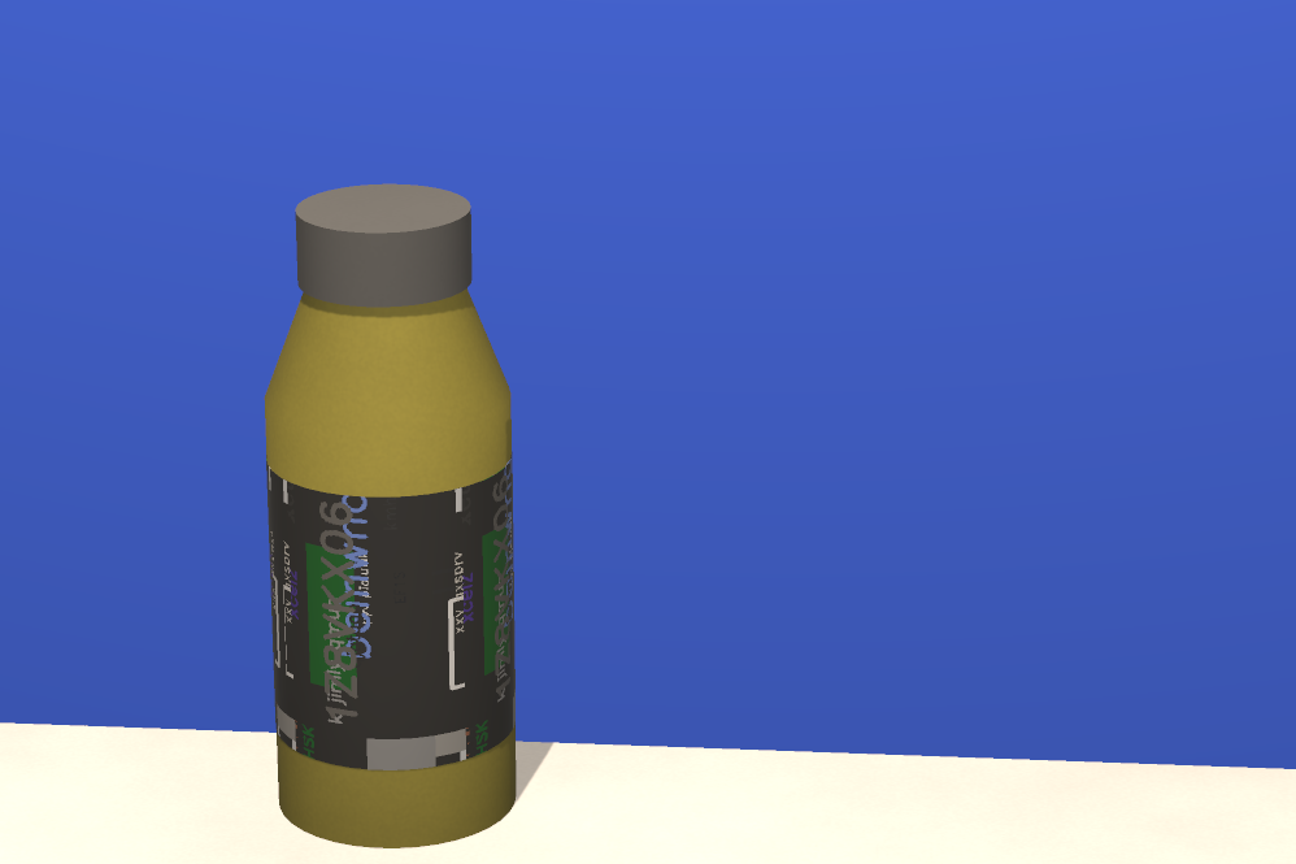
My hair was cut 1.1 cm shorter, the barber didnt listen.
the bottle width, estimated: 4.2 cm
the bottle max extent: 11.6 cm
